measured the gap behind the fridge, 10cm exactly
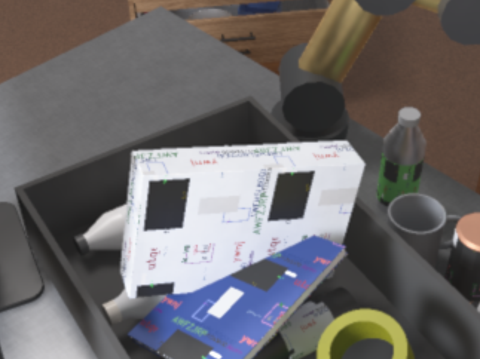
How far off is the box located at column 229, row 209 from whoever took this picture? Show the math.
True size: about 28.9 cm
Edge pixels: (126, 224), (350, 213)
Size in the image = sqrt((350 - 126)^2 + (224 - 213)^2) = 224 px
Focal length: about 850 px
Distance from the camera = focal length * true size / size in the image = 850 * 28.9 / 224 = 109.7 cm
